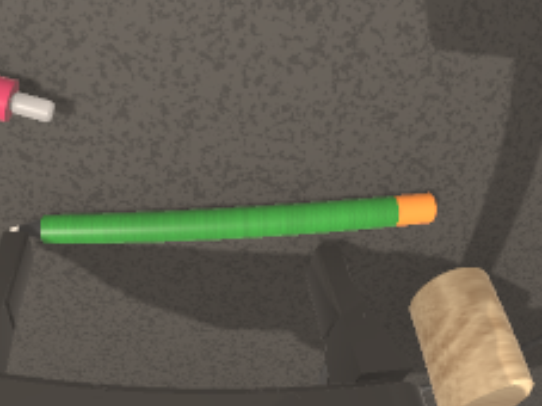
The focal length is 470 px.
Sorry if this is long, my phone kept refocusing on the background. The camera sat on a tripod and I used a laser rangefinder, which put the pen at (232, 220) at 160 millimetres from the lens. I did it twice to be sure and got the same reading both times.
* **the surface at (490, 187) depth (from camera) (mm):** 178
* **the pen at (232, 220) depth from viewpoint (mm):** 160
